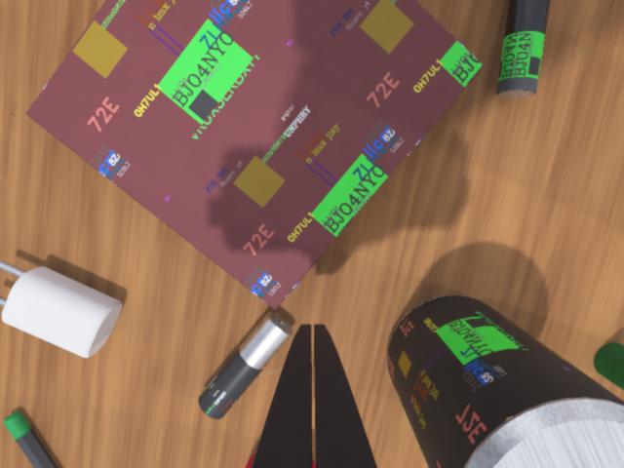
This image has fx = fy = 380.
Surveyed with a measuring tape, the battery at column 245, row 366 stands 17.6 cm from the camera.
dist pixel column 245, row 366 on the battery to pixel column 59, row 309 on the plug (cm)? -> 8.4
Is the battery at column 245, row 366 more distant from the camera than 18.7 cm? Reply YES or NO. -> NO
